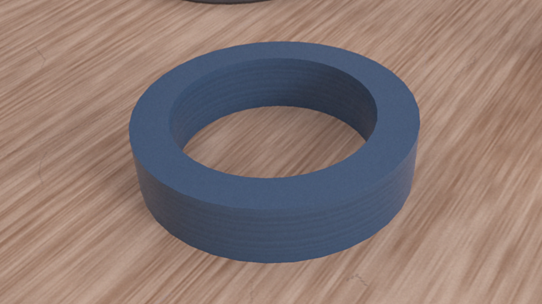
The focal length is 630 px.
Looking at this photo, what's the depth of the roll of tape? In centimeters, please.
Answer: 19.1 cm
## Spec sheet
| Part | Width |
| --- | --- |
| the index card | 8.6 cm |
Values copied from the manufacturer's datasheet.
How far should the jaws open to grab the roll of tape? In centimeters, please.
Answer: 9.5 cm
